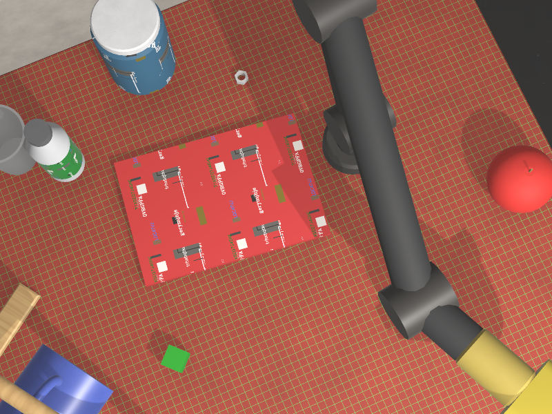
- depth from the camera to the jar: 105 cm
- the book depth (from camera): 115 cm
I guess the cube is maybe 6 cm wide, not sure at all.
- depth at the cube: 109 cm
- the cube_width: 3 cm
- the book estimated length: 24 cm
